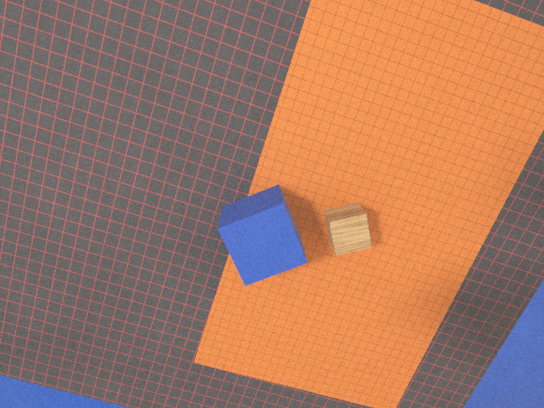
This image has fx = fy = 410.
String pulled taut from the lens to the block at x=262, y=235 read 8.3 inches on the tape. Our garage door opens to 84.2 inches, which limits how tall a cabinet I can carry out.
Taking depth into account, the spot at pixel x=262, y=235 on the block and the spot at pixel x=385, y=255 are 3.6 inches apart.
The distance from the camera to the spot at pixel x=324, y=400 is 11.5 inches.
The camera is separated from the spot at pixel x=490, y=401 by 38.1 inches.
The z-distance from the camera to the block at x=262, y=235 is 8.3 inches.
